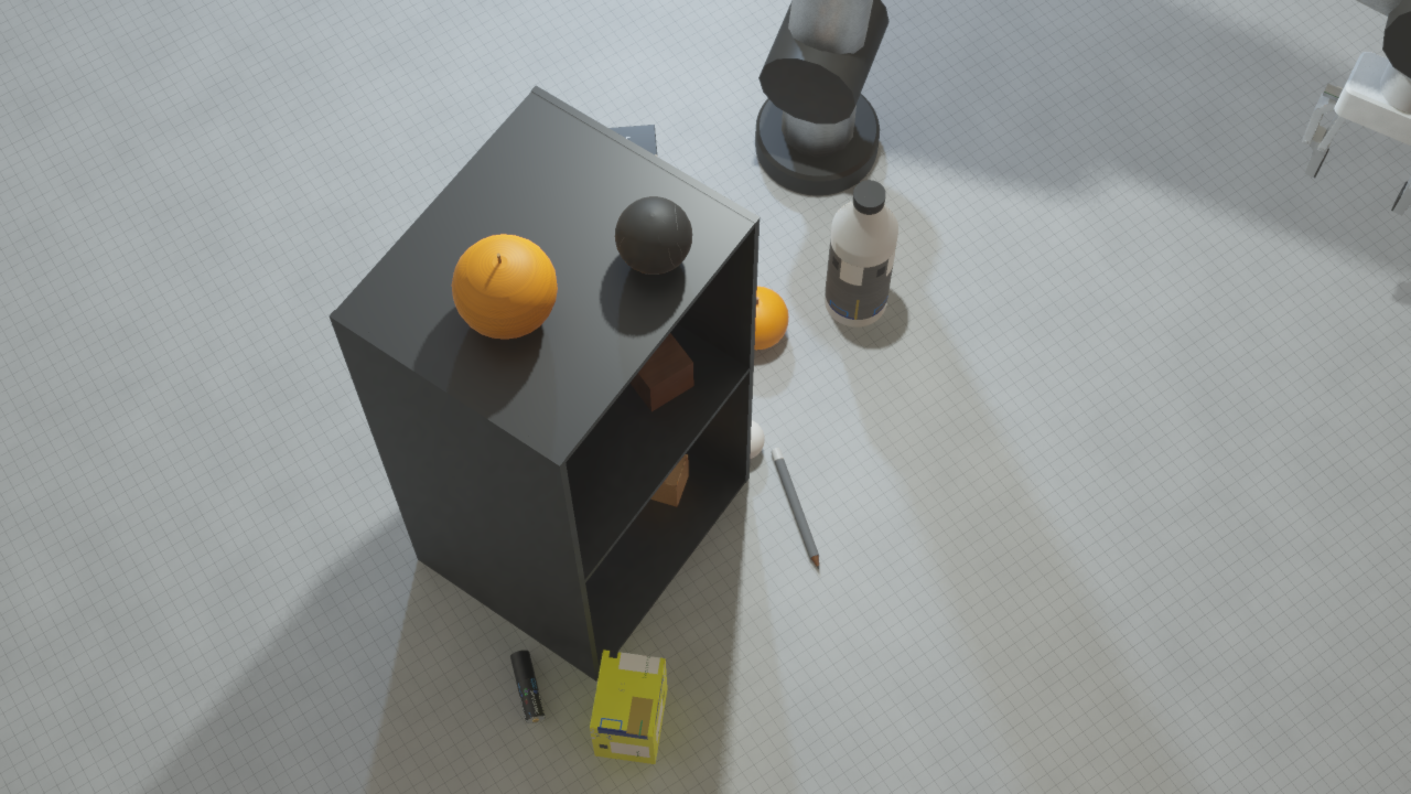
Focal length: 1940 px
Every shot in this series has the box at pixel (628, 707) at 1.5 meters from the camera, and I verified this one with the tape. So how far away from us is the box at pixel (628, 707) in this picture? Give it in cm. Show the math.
Distance ≈ 150.0 cm (as stated)
No estimate is needed, so the answer is 150.0 cm.
